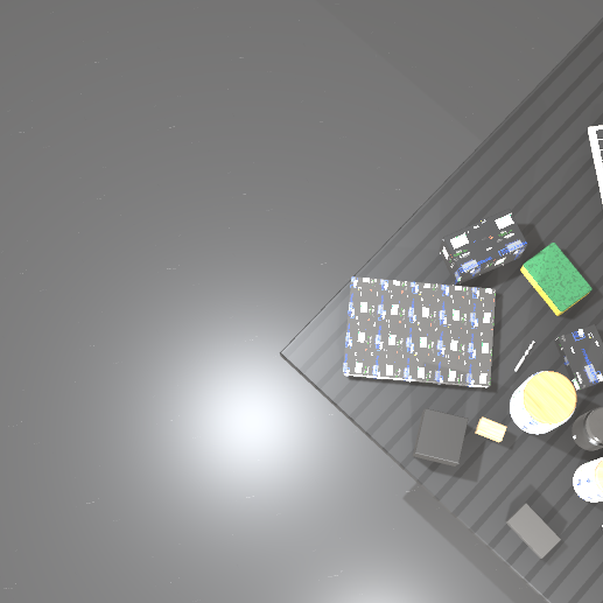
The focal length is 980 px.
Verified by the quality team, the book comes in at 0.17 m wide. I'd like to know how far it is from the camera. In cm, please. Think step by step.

Actual size = 17.0 cm (your figure)
Edges: (416, 382), (424, 283)
Size in the image = √((424 - 416)² + (382 - 283)²) = 99 px
Depth = focal length · actual size / size in the image = 980 · 17.0 / 99 = 168.3 cm
